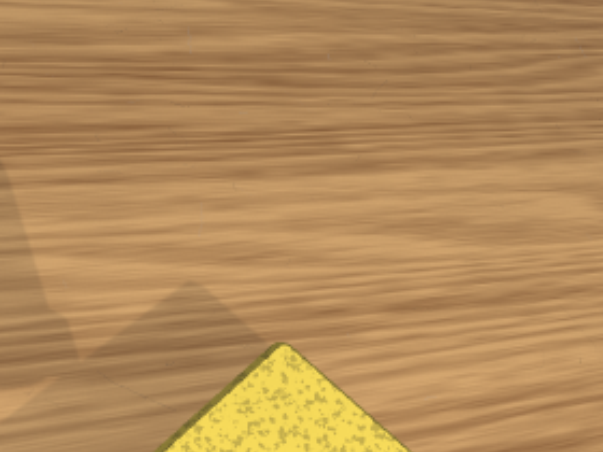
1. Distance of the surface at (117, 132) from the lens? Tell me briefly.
The camera sees the surface at (117, 132) at a depth of 9.3 inches.
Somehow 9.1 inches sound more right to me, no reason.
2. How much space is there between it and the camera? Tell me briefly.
The depth of the surface at (117, 132) is 9.3 inches.
